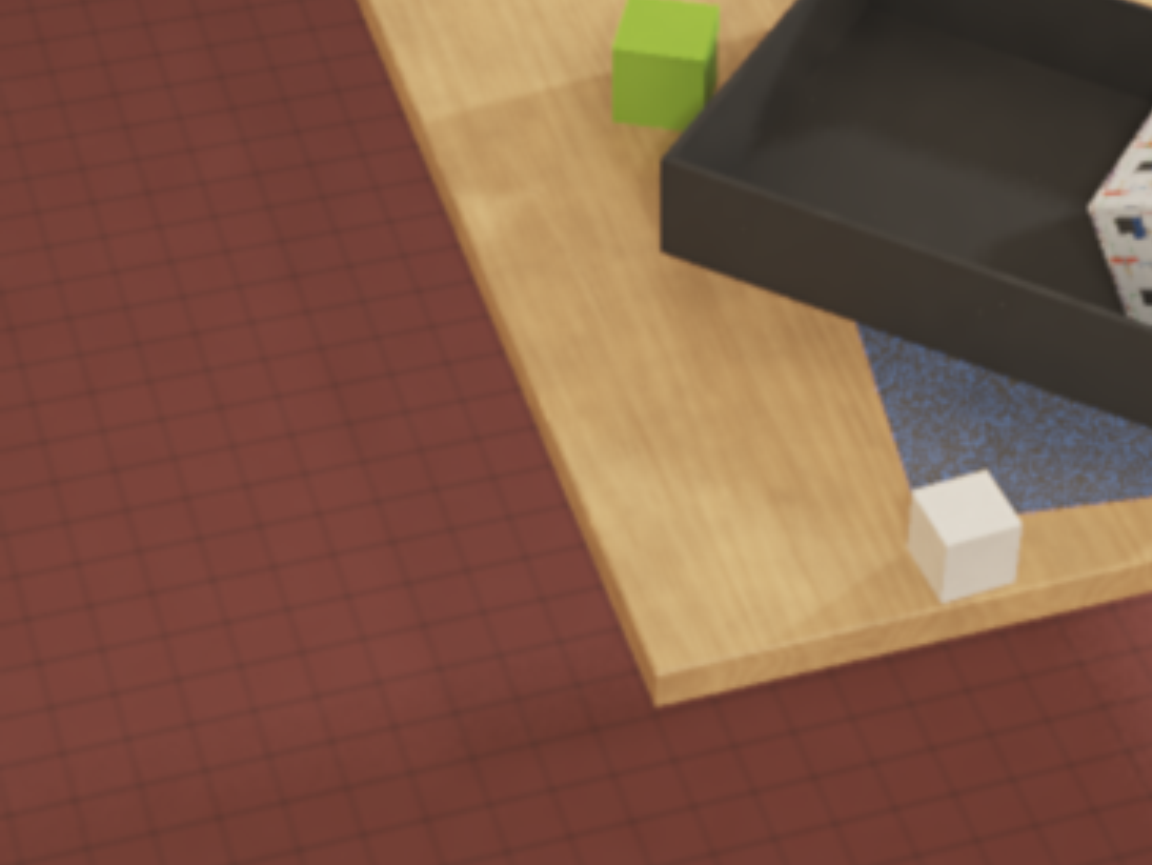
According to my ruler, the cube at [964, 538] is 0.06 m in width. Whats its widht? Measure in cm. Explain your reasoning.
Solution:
Real span ~ 6.0 cm (as stated)
No estimate is needed, so the answer is 6.0 cm.
